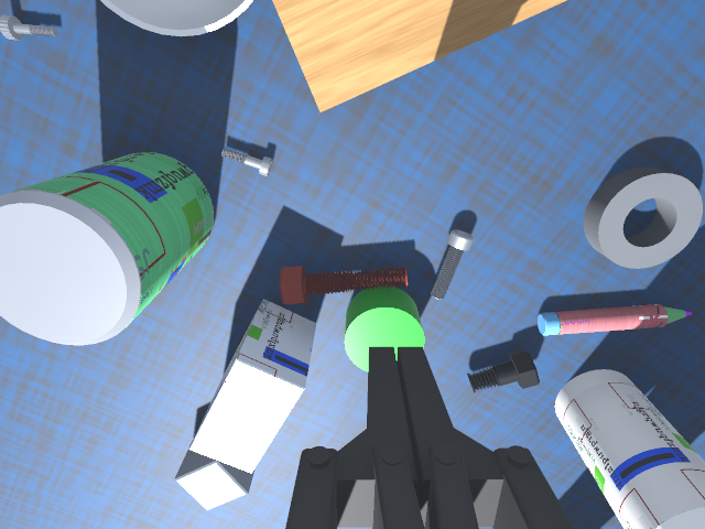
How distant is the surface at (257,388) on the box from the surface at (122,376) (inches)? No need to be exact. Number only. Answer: 6
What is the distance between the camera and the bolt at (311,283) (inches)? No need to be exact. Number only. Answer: 11
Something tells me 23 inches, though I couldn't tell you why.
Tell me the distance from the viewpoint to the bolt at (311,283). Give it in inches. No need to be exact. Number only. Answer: 11
